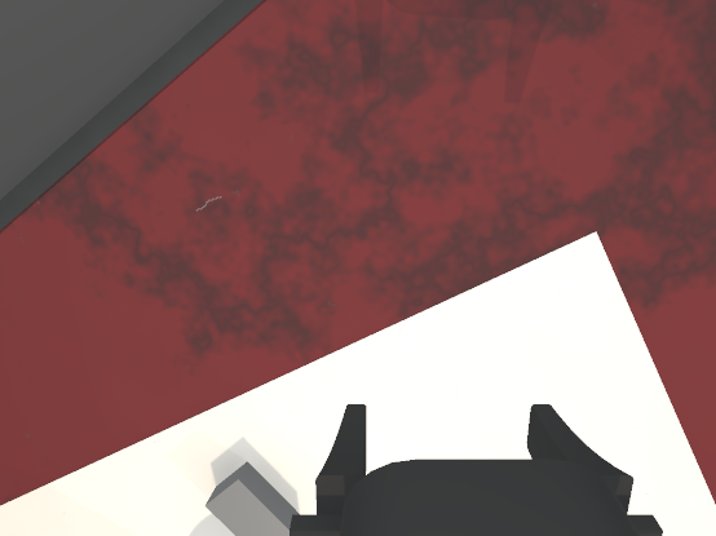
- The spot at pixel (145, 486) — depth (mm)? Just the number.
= 320
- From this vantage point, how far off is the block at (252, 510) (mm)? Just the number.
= 297
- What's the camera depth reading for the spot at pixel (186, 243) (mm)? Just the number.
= 283
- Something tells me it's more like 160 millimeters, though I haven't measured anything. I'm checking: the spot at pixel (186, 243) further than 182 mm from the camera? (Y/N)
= Y
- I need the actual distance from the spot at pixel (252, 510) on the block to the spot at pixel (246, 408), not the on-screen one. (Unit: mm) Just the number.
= 56
